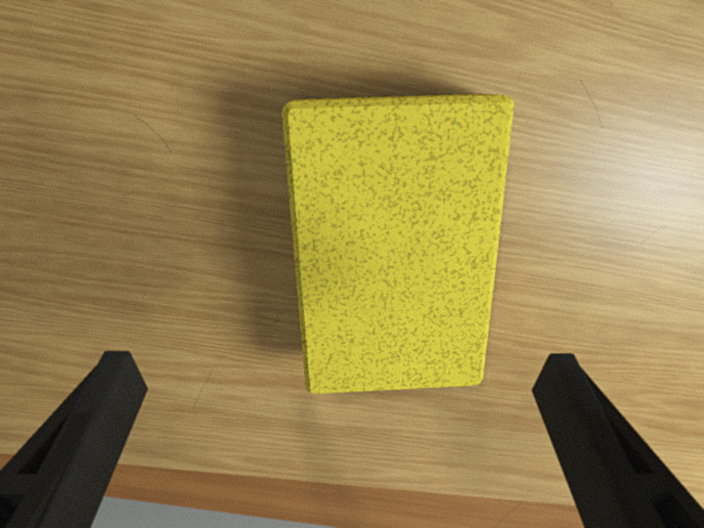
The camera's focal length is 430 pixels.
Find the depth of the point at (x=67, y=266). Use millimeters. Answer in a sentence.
Along the camera's viewing axis, the point at (x=67, y=266) is 171 mm out.

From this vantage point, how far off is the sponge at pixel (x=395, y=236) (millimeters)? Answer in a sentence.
The z-distance from the camera to the sponge at pixel (x=395, y=236) is 142 mm.

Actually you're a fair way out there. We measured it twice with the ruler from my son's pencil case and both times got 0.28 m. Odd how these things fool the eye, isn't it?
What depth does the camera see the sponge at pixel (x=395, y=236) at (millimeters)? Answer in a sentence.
The camera depth at the sponge at pixel (x=395, y=236) is 280 mm.

